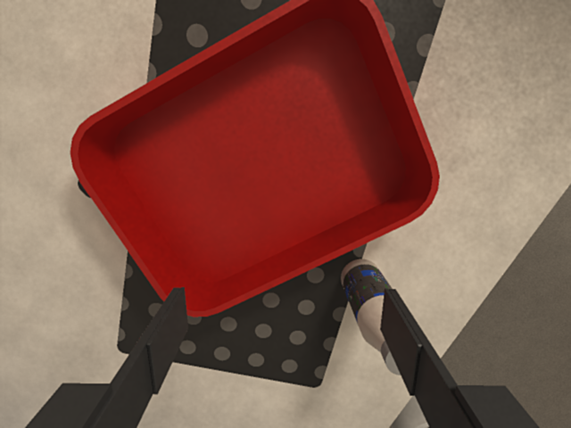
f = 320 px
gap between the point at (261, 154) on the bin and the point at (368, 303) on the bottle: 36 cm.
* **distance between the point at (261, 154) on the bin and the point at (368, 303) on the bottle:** 36 cm
